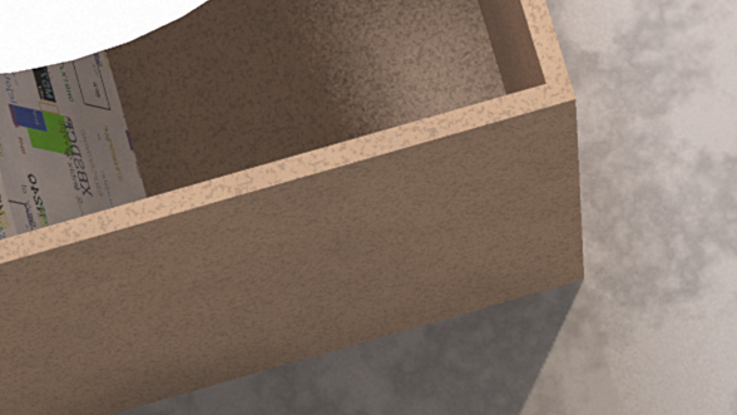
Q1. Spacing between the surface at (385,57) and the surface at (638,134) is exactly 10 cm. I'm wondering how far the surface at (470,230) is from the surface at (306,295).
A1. 7 cm.

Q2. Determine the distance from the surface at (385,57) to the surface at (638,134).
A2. 10 cm.

